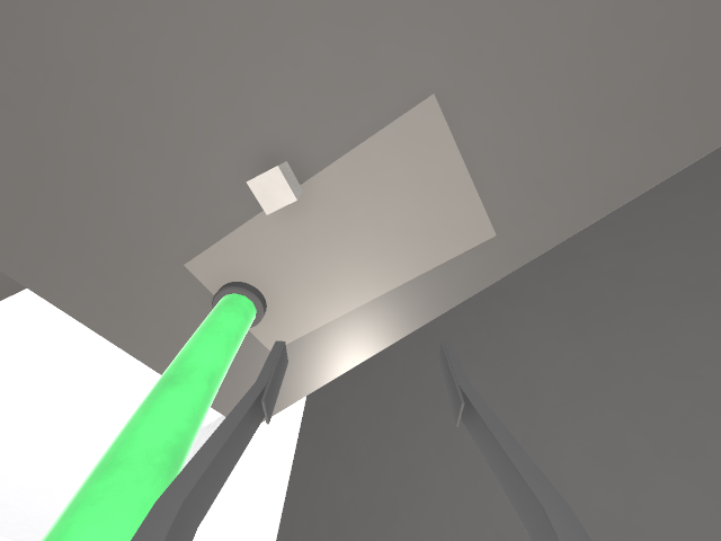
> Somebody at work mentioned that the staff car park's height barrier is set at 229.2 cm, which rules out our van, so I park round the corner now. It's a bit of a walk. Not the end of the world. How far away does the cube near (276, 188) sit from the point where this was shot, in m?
0.381 m
